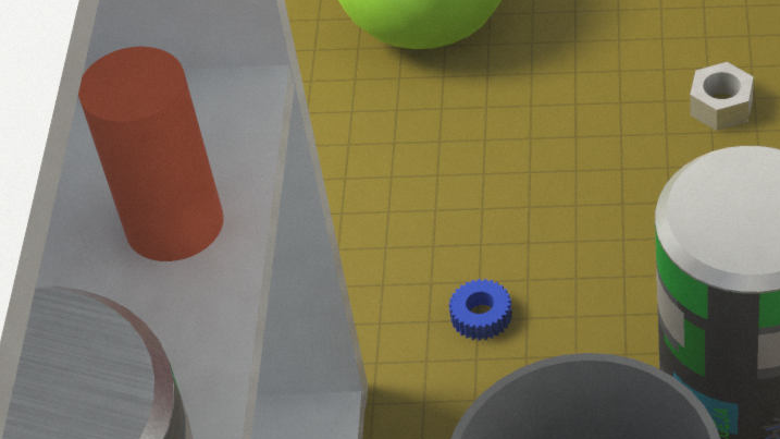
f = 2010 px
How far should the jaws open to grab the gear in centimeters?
2.4
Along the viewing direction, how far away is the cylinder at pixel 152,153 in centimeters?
55.4
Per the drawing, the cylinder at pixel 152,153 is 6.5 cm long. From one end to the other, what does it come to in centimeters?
6.5
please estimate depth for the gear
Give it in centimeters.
79.5
